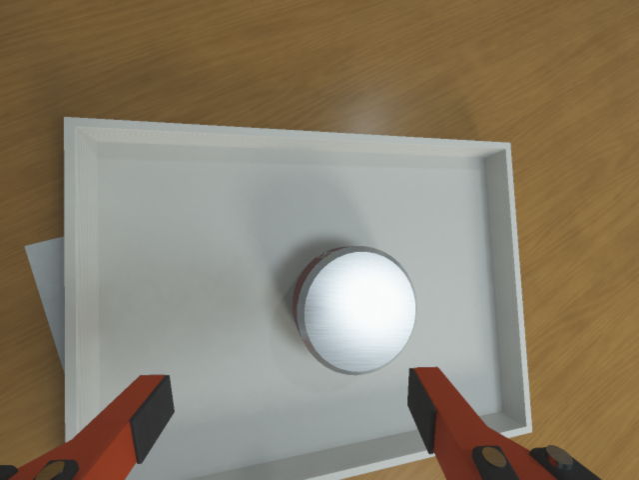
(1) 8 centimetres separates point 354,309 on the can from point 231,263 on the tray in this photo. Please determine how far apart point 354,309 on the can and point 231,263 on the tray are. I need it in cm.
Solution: 8
